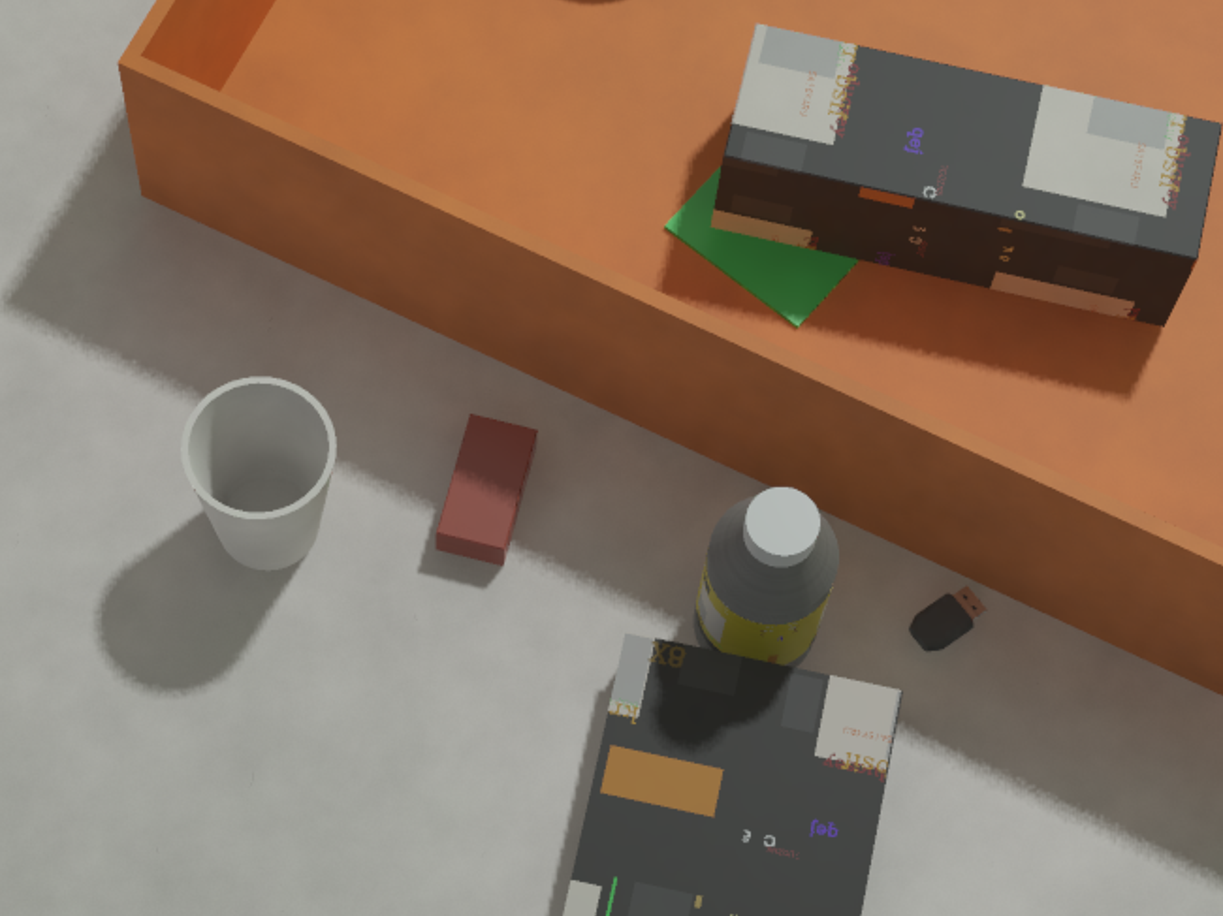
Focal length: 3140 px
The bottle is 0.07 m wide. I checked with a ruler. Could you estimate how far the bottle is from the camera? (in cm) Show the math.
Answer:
Physical size ≈ 7.0 cm (given)
Endpoints: (705, 558), (830, 586)
Apparent size = √((830 - 705)² + (586 - 558)²) = 128 px
Distance = focal length · physical size / apparent size = 3140 · 7.0 / 128 = 171.7 cm
